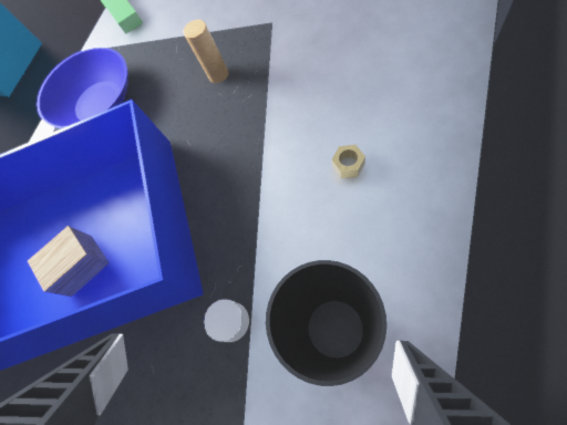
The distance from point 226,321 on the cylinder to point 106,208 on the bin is 22.8 cm.
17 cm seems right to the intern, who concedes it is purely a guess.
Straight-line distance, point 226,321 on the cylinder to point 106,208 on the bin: 22.8 cm.
